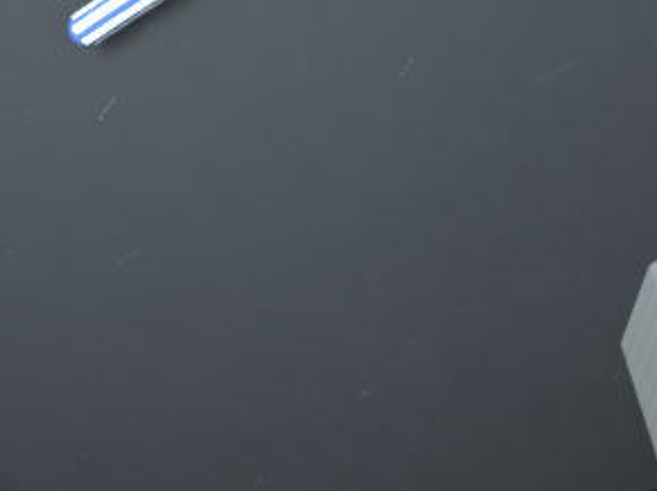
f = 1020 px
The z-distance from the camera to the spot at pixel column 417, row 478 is 0.63m.
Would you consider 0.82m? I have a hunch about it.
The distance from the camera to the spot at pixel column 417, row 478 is 0.63m.
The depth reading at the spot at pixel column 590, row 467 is 0.61m.
